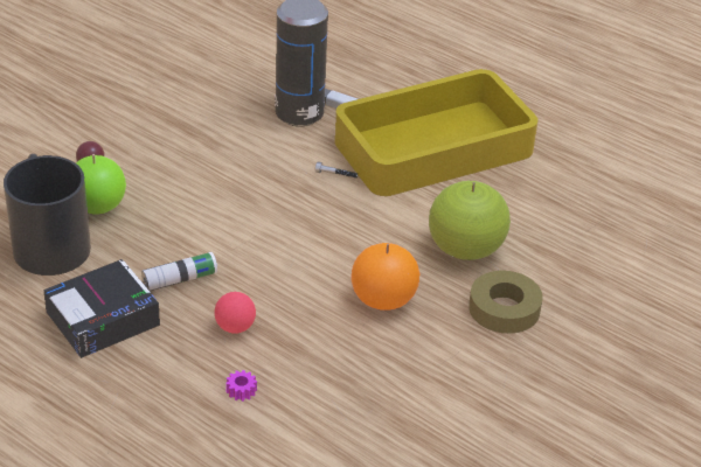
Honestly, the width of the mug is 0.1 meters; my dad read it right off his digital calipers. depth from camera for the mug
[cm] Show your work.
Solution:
Real size ≈ 10.0 cm (given)
Endpoints: (9, 217), (86, 210)
Apparent size = √((86 - 9)² + (217 - 210)²) = 77 px
Focal length ≈ 1520 px
Distance = focal length × real size / apparent size = 1520 × 10.0 / 77 = 197.4 cm
